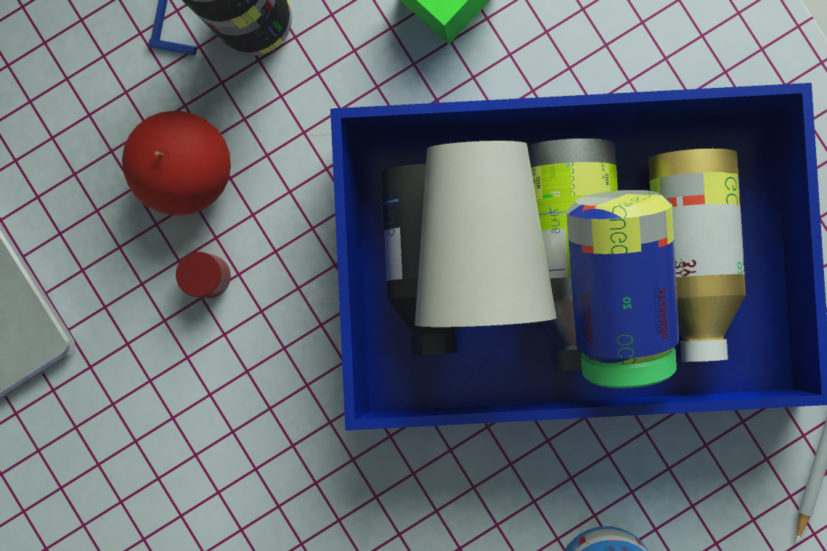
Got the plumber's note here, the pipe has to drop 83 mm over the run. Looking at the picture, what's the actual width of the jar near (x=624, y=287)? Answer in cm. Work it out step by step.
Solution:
Distance ≈ 65.5 cm
Edges: (572, 292), (676, 285)
Apparent span = √((676 - 572)² + (292 - 285)²) = 104 px
Focal length ≈ 1120 px
Actual span = distance × apparent span / focal length = 65.5 × 104 / 1120 = 6.1 cm
